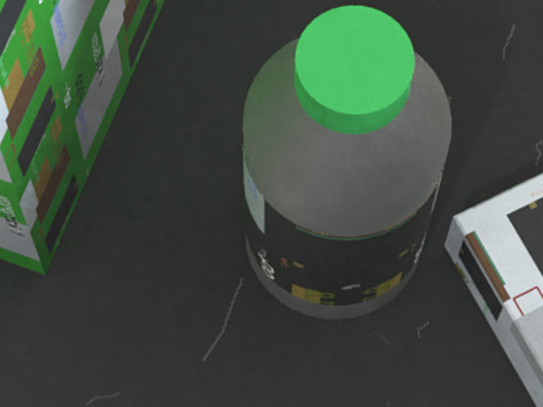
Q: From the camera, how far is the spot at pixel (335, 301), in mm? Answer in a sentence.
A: The spot at pixel (335, 301) has a depth from the camera of 556 millimetres.
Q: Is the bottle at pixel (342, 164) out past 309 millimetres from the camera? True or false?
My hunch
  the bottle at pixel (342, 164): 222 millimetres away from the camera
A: true
